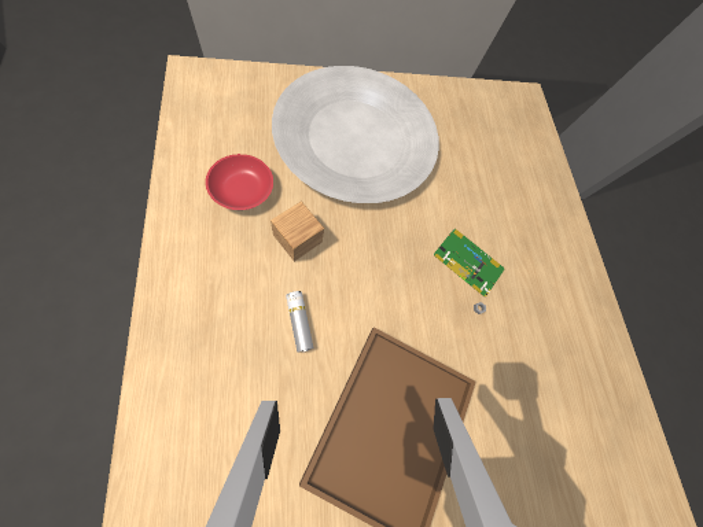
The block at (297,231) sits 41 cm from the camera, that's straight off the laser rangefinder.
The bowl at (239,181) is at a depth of 47.1 cm.
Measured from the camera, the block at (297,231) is 41 cm away.
